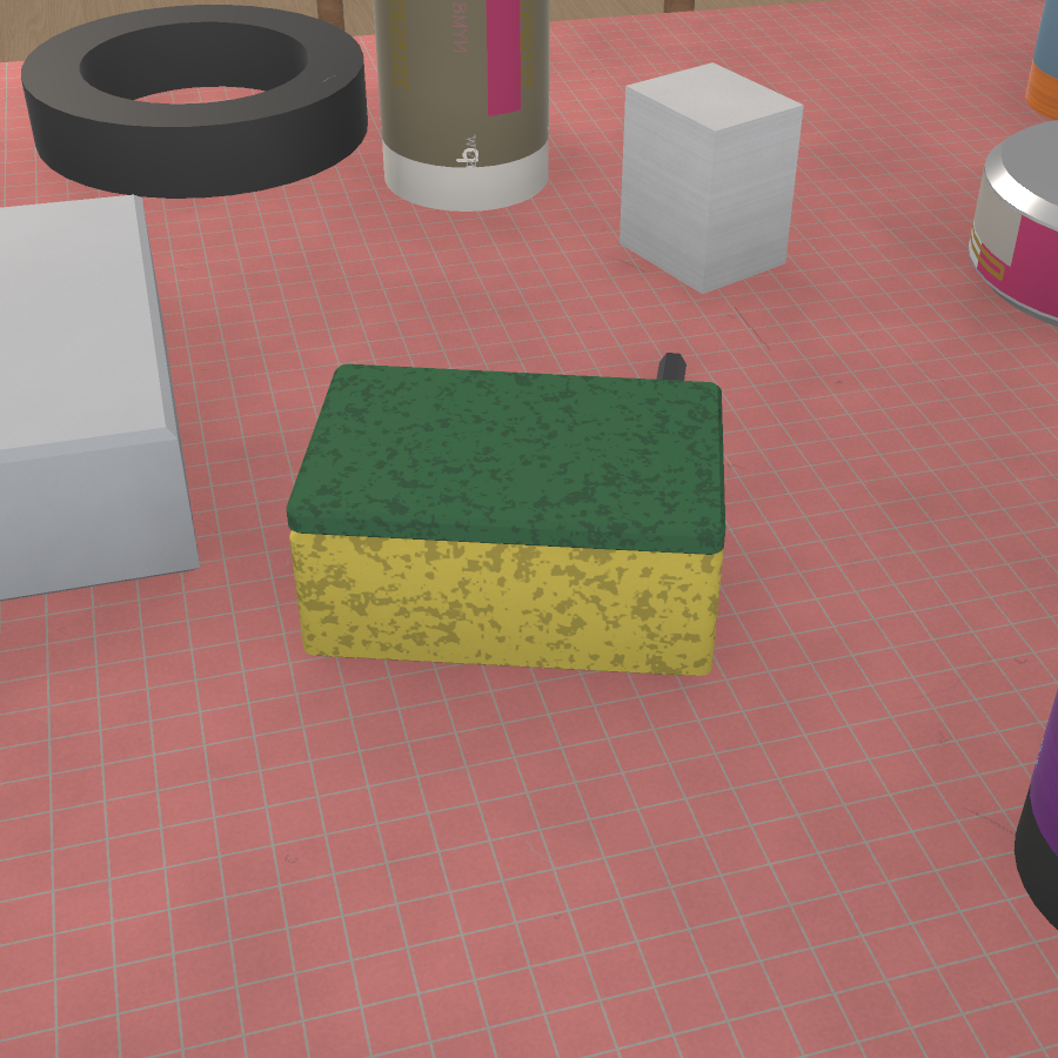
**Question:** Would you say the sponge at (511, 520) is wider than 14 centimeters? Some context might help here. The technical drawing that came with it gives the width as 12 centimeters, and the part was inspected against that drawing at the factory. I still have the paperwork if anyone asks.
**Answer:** no

